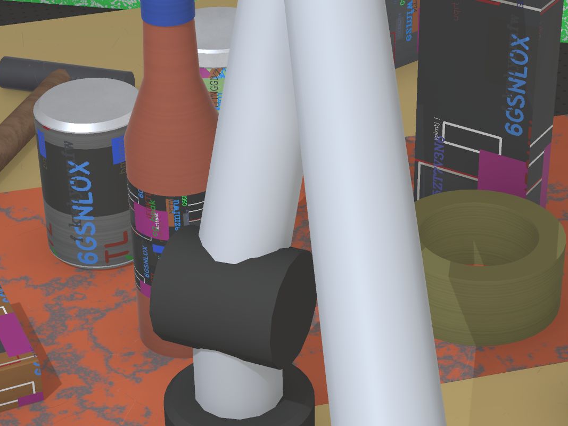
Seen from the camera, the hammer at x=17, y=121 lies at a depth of 114 cm.
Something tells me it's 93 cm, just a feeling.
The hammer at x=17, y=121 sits 114 cm from the camera.
